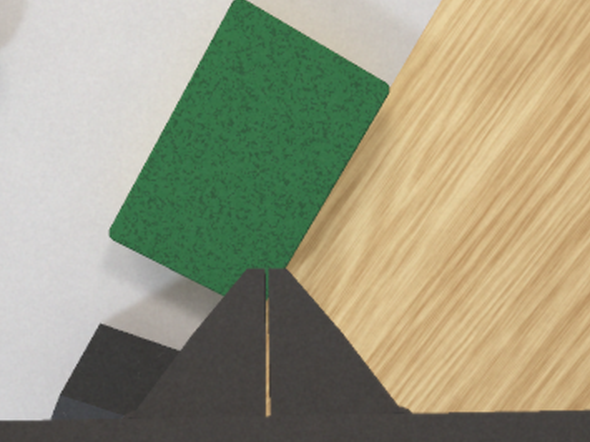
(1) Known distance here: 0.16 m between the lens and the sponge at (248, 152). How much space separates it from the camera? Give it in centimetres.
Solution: 16 cm
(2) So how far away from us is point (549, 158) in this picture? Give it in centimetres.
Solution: 19 cm
